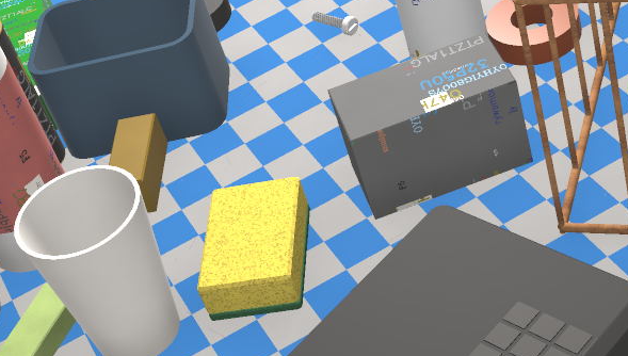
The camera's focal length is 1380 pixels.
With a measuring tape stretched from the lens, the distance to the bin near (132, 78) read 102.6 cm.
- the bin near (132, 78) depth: 102.6 cm
